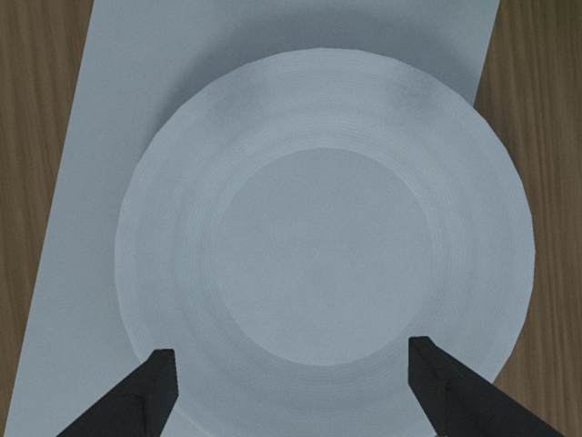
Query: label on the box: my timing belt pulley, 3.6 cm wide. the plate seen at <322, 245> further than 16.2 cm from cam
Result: yes
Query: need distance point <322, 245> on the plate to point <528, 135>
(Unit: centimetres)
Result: 14.6
